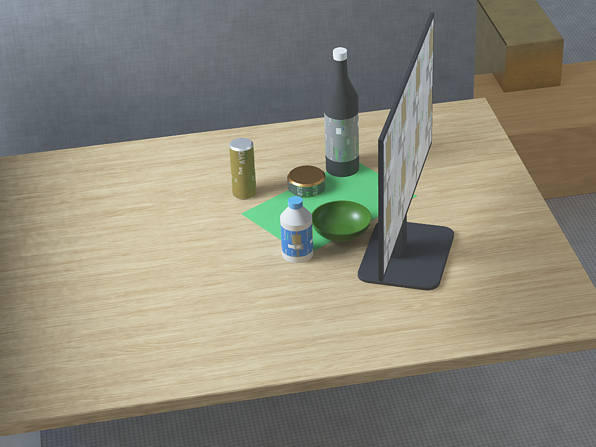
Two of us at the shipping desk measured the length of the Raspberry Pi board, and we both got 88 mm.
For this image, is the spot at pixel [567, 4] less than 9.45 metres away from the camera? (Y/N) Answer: Y
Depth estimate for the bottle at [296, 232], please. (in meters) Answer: 3.01 metres
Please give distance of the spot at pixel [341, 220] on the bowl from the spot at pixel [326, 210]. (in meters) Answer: 0.04 metres
